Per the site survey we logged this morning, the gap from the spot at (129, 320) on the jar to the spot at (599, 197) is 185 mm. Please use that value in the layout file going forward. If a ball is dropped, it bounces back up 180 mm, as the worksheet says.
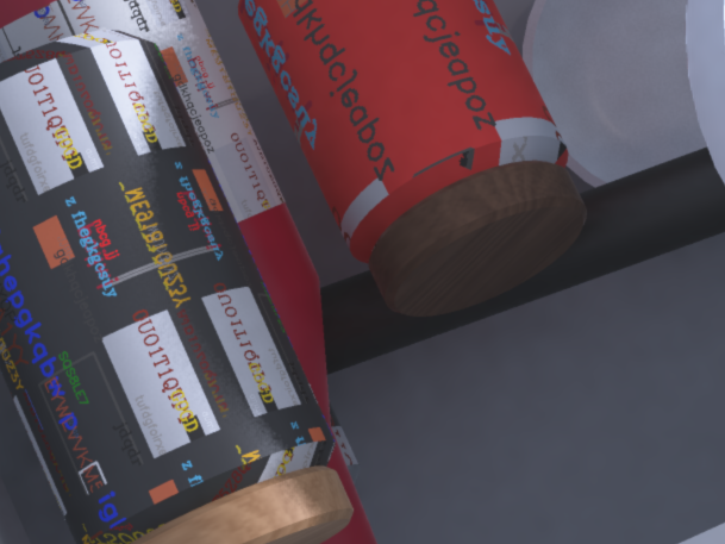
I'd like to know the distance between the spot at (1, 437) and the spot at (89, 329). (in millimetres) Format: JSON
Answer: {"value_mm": 195}
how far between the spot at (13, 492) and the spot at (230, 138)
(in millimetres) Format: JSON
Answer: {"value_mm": 155}
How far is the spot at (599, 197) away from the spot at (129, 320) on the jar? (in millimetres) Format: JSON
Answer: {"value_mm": 185}
